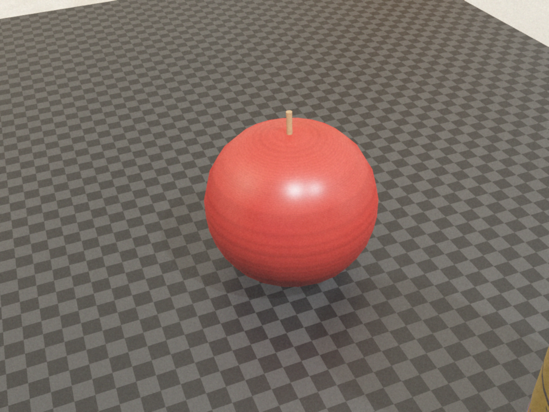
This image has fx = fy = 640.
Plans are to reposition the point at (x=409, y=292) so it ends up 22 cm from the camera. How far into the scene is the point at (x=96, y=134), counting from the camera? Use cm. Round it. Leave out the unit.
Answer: 41
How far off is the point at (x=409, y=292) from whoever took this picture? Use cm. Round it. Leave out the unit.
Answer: 29
